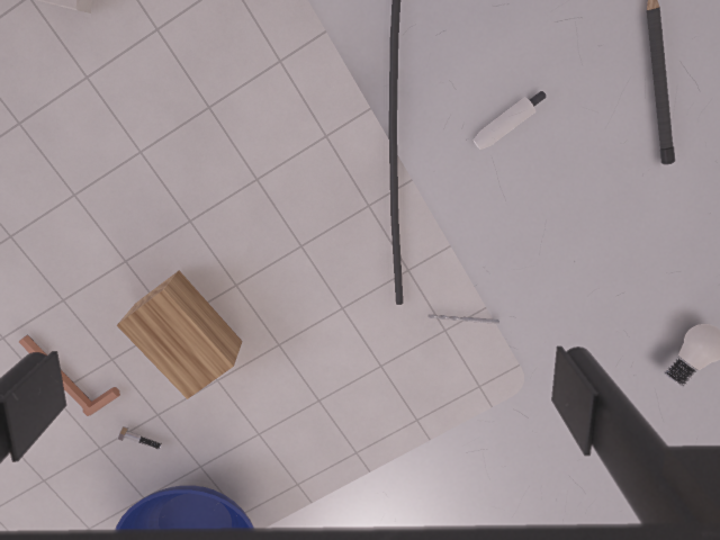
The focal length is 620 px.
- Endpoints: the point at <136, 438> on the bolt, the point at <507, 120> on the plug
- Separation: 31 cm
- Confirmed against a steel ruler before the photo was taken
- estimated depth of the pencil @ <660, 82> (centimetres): 35
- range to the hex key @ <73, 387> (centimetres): 40
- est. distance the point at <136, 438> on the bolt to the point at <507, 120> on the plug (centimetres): 31
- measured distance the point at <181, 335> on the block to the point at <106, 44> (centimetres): 17
